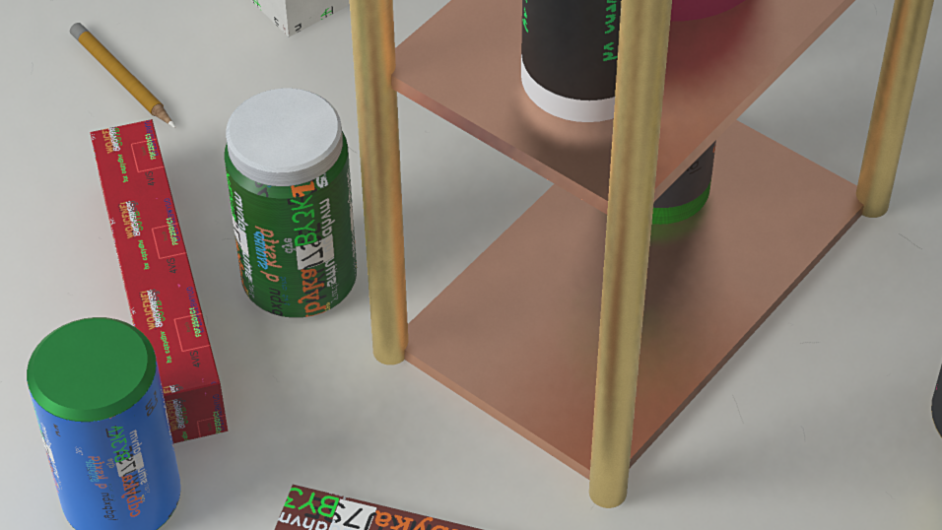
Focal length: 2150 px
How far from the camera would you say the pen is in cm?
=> 137.9 cm
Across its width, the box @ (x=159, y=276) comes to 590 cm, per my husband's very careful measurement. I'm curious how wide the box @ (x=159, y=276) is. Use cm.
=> I think there's been a mix-up: it looks like 3.8 cm, not 590 cm.
